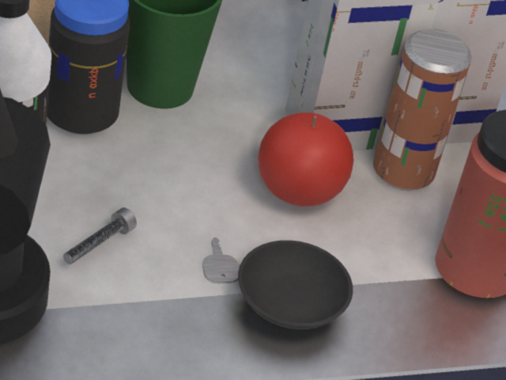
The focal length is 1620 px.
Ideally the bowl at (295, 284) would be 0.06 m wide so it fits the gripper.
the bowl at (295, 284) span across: 0.09 m.
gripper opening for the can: 0.05 m.
